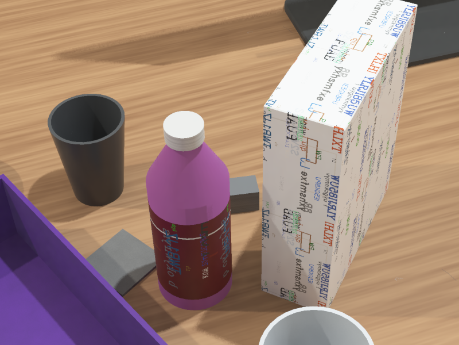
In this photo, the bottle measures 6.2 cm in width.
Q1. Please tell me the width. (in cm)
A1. 6.2 cm.

